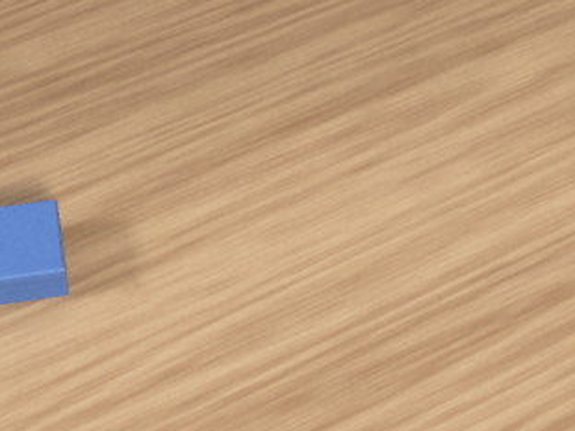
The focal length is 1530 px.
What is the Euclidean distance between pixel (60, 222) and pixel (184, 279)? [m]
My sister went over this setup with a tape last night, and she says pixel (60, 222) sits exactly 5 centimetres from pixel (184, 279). I get 0.05 metres.
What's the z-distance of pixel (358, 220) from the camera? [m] It's 0.556 metres away.
